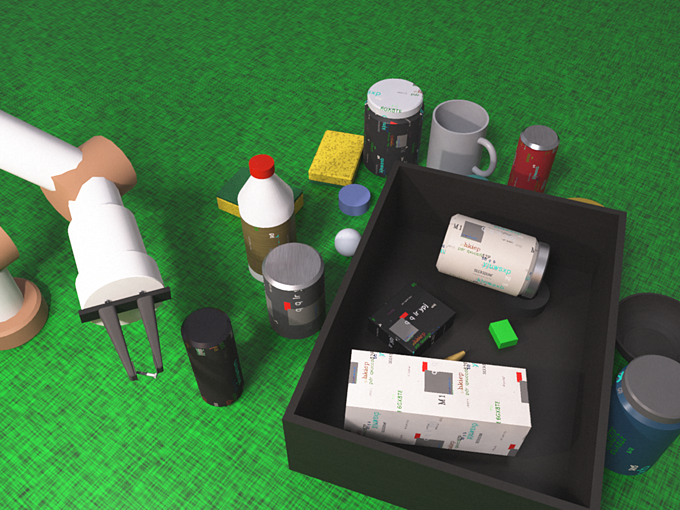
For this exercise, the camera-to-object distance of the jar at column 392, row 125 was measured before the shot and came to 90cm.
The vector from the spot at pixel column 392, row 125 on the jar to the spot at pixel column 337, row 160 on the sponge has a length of 11.1cm.
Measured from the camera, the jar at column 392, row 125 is 90cm away.
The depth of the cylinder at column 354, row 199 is 92.4cm.
